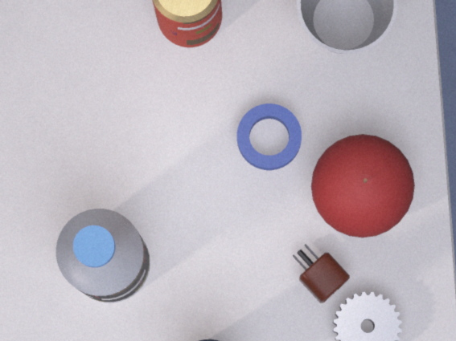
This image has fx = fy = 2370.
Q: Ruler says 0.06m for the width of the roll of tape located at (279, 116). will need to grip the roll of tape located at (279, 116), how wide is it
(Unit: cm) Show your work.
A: Real size ≈ 6.0 cm, as given
There's nothing to calculate: the width is 6.0 cm.
